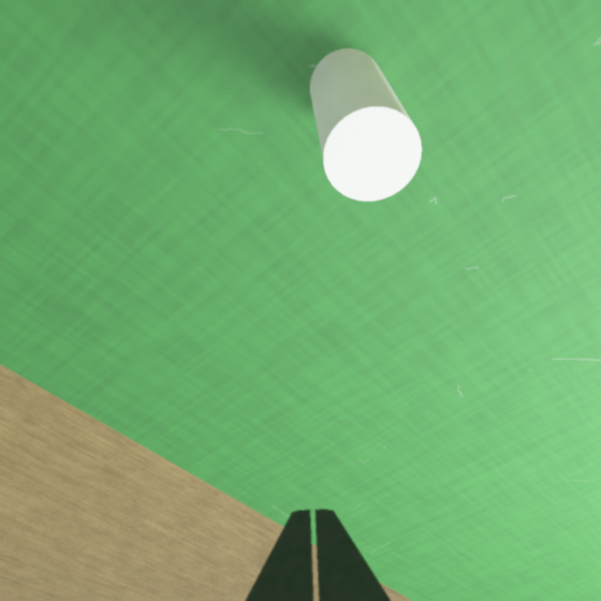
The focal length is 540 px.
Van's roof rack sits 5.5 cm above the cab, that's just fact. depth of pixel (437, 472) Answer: Looks like 36.4 cm.
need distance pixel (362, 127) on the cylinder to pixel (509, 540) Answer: About 38.8 cm.
